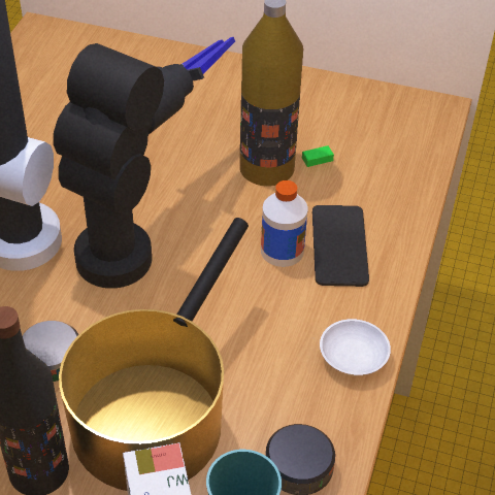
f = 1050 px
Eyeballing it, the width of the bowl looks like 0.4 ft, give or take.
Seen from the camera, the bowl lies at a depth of 4.7 ft.
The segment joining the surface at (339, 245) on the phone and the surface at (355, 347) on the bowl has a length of 0.6 ft.
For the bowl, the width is 0.3 ft.
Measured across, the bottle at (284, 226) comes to 0.2 ft.
